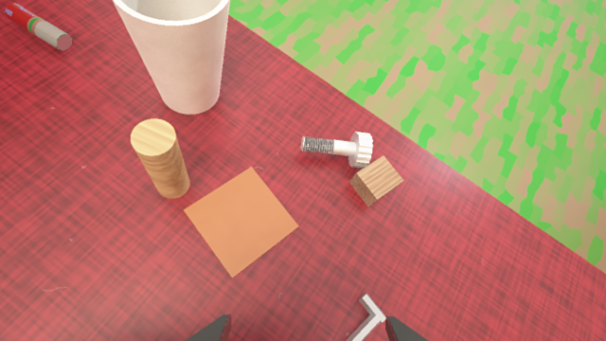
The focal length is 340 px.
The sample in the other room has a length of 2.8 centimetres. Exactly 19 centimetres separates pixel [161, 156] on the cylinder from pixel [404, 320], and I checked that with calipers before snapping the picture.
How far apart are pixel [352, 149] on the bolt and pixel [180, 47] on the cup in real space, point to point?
approx. 14 centimetres
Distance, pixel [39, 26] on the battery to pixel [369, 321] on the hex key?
approx. 32 centimetres
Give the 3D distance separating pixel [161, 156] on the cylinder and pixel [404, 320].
19 centimetres
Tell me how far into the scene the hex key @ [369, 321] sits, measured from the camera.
approx. 22 centimetres
